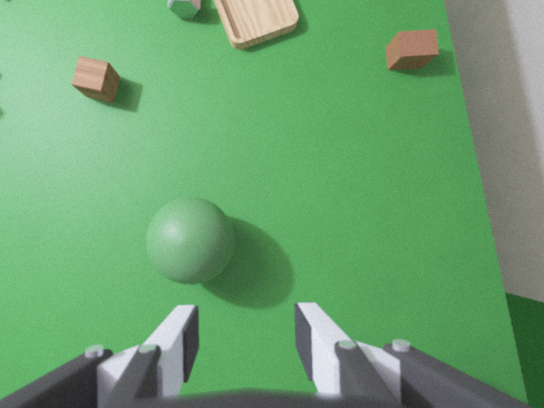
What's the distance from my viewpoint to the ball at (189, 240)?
Somewhere near 19.3 cm.
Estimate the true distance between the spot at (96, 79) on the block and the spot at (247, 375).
Looks like 28 cm.
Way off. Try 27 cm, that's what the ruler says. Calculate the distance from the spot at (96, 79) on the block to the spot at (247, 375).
That's given as 27 cm.
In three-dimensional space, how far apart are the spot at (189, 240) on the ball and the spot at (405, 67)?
I get 24 cm.
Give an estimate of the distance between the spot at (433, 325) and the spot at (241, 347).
Straight line: 16.4 cm.
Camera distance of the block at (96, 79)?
The camera is 22.3 cm from the block at (96, 79).
